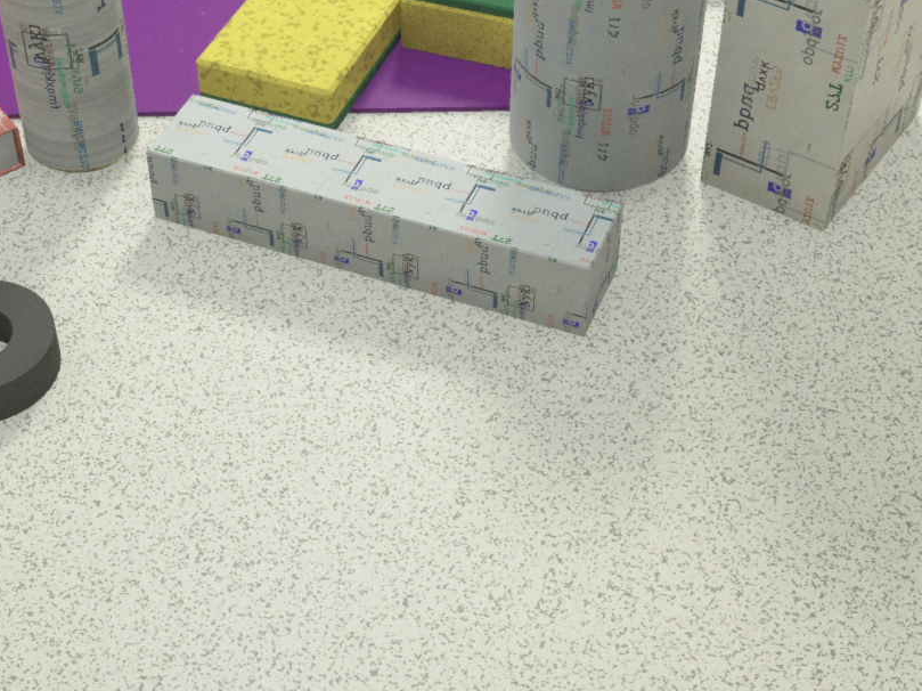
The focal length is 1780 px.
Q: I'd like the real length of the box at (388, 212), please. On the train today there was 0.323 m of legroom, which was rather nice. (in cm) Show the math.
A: Depth ≈ 76.2 cm
Endpoints: (146, 153), (614, 272)
Span in the image = √((614 - 146)² + (272 - 153)²) = 483 px
True span = depth × span in the image / focal length = 76.2 × 483 / 1780 = 20.7 cm
